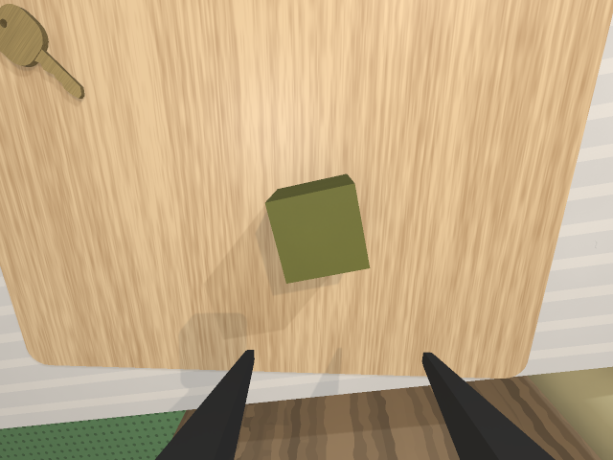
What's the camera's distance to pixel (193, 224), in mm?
roughly 186 mm
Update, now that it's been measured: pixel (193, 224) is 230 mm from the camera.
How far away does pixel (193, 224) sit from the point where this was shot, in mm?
230 mm
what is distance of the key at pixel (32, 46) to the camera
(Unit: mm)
roughly 196 mm
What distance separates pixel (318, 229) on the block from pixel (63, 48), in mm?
roughly 209 mm
